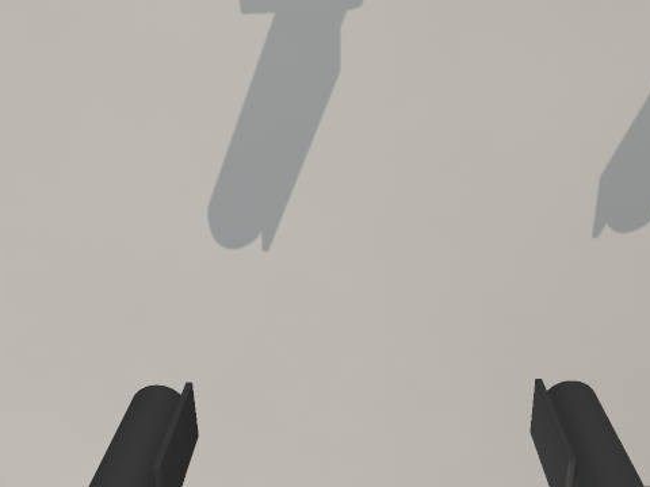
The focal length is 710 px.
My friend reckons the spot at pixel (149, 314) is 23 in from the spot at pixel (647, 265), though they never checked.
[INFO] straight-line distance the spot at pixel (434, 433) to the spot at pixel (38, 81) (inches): 4
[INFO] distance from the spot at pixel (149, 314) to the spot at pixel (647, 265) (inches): 4
